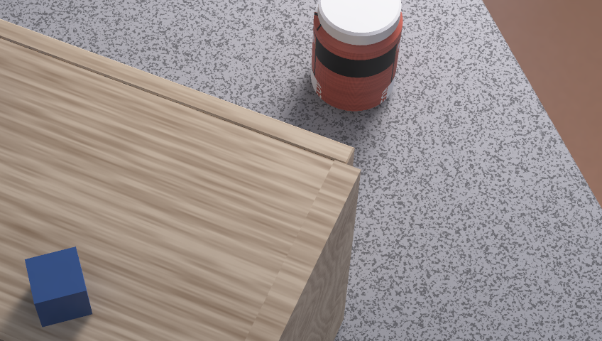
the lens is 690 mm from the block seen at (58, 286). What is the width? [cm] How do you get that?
Distance ≈ 69.0 cm (given)
Endpoints: (32, 293), (84, 280)
Span in pixels = √((84 − 32)² + (293 − 280)²) = 54 px
Focal length ≈ 1240 px
True span = distance × span in pixels / focal length = 69.0 × 54 / 1240 = 3.0 cm
